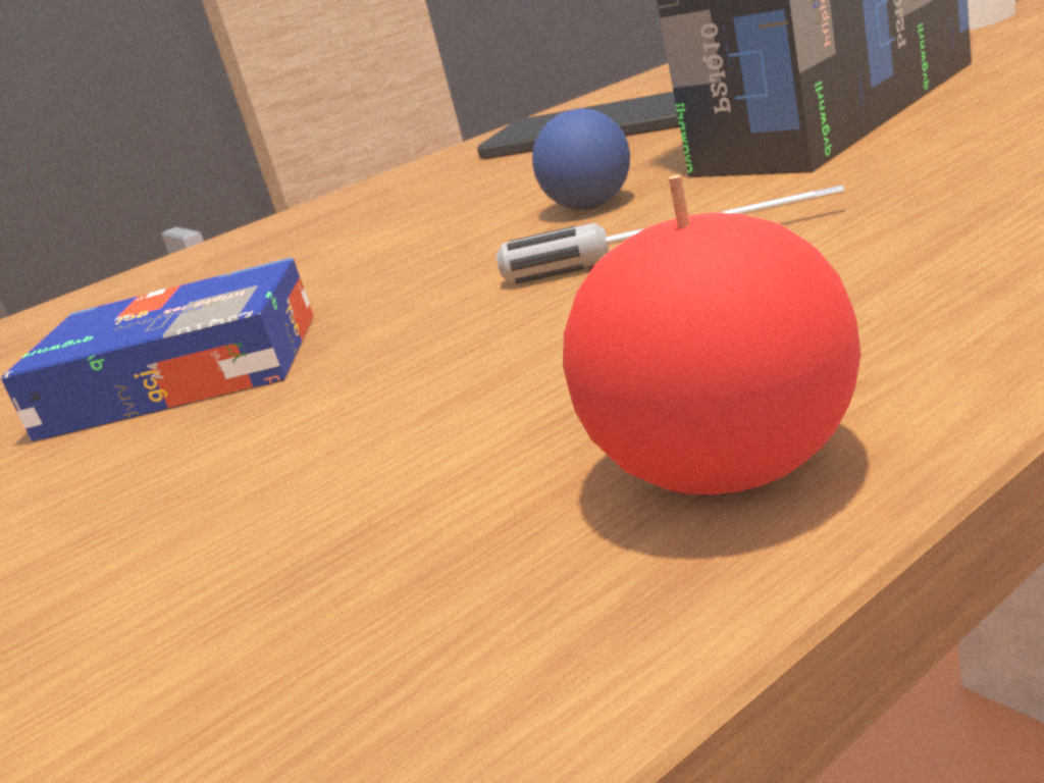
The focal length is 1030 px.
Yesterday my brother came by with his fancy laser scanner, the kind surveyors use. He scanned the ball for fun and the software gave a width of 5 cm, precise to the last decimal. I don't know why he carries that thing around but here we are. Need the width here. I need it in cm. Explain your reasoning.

Physical span = 5.0 cm (as stated)
There's nothing to calculate: the width is 5.0 cm.
